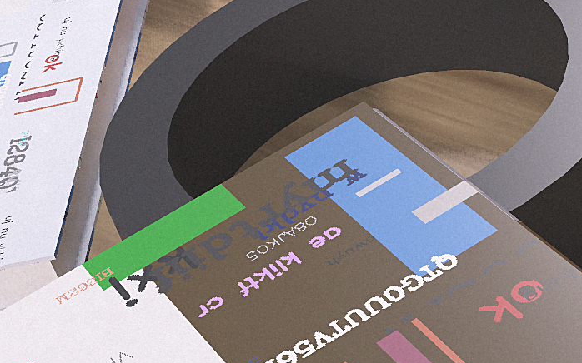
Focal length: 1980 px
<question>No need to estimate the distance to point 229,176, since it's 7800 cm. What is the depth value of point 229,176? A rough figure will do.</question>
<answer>About 39 cm, going by the photo. Is 7800 cm a typo?</answer>
